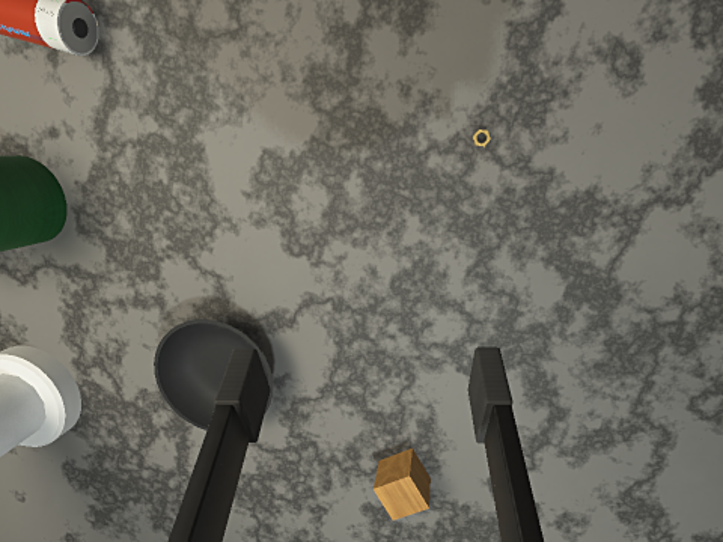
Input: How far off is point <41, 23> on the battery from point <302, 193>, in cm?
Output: Around 18.5 centimeters.
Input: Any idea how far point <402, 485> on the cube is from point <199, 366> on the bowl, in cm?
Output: 18.5 centimeters or so.
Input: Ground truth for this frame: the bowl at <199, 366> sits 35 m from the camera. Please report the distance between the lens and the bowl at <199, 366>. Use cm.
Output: That 35 m doesn't fit this picture. I'd estimate 35.2 centimeters.
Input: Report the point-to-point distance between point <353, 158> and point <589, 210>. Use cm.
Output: Roughly 15.8 centimeters.
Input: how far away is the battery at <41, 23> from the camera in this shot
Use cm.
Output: 27.1 centimeters, roughly.
